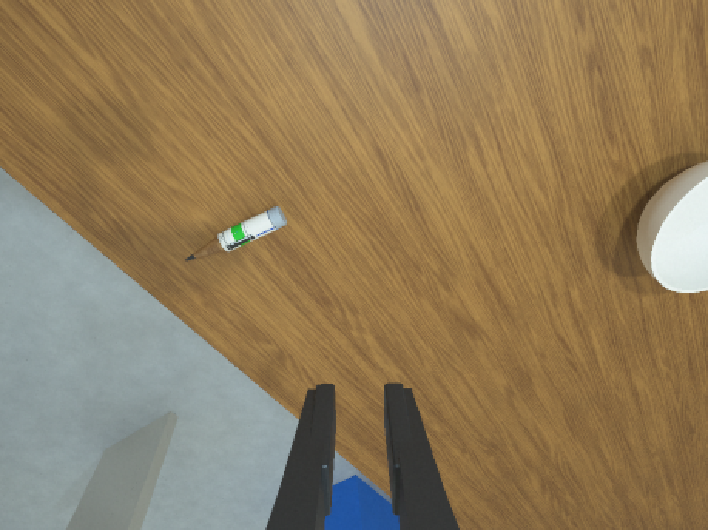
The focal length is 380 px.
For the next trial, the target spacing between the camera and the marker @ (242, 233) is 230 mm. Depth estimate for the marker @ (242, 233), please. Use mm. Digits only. 290
